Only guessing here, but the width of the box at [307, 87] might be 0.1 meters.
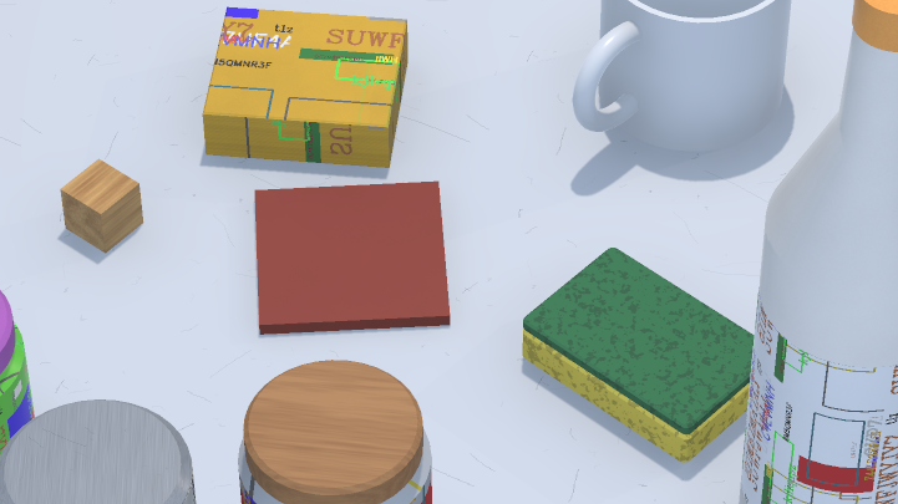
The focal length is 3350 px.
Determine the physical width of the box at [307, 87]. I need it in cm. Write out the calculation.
Distance from the camera ≈ 150.2 cm
Edge pixels: (210, 80), (402, 93)
Size in pixels = √((402 − 210)² + (93 − 80)²) = 192 px
True size = distance from the camera × size in pixels ÷ focal length = 150.2 × 192 ÷ 3350 = 8.6 cm
